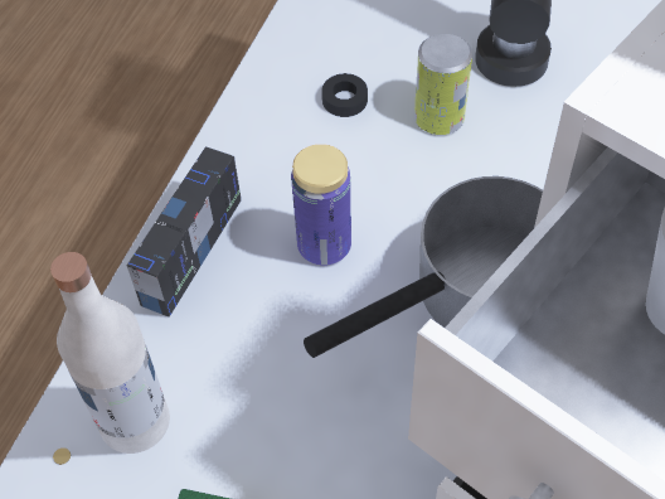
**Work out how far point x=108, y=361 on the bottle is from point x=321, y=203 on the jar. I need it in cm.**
roughly 30.1 cm

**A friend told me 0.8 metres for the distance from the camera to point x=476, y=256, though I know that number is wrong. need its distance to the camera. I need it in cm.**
roughly 121.5 cm

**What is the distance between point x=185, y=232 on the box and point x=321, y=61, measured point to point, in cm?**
roughly 38.5 cm

